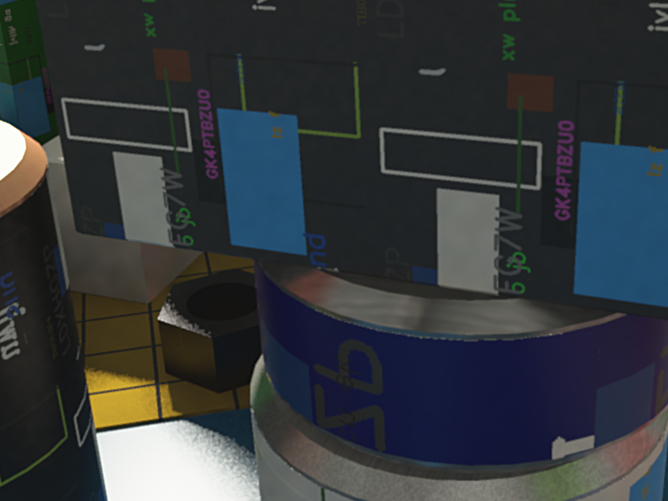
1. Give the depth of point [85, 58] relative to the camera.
19 centimetres
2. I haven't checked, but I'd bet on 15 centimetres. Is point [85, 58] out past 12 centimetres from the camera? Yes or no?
yes
